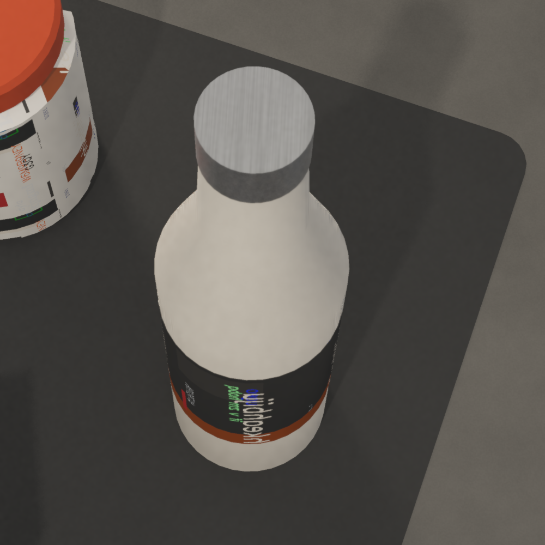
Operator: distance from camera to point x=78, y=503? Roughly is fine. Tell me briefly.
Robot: It's 22 inches away.
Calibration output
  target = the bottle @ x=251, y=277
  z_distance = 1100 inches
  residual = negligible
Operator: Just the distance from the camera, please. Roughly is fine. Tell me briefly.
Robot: That 1100 inches doesn't fit this picture. I'd estimate 16 inches.
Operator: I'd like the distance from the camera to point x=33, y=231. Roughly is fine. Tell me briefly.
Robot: The camera is 23 inches from point x=33, y=231.
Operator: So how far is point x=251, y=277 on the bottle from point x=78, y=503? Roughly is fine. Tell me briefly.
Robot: Straight line: 7 inches.
